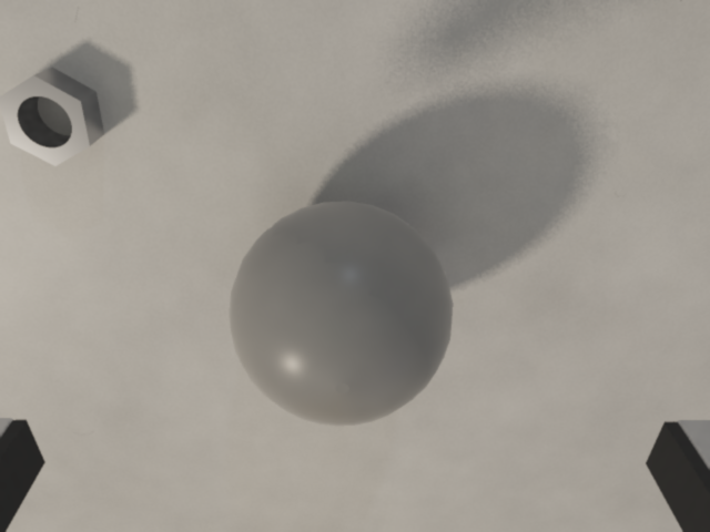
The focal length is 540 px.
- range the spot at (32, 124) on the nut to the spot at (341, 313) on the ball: 9cm
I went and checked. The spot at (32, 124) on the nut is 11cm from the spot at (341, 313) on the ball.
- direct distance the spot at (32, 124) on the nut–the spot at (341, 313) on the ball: 11cm
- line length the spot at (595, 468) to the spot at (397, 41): 21cm
